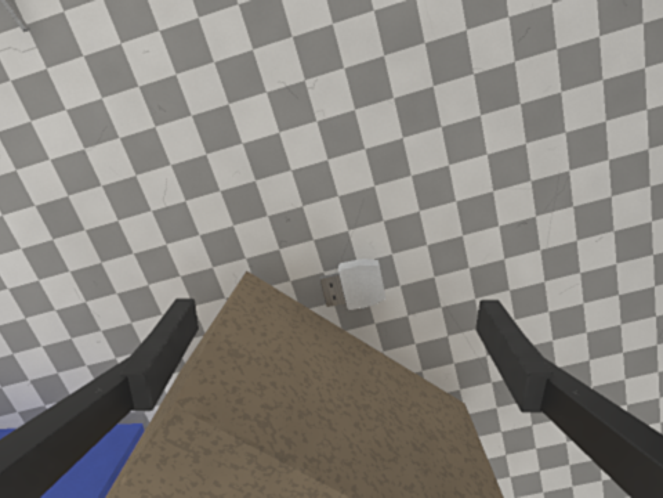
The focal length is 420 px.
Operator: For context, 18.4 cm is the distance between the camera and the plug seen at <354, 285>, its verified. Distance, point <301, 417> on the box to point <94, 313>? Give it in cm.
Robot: 12.4 cm.
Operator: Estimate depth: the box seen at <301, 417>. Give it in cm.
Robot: 13.1 cm.
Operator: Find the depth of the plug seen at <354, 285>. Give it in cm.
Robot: 18.4 cm.
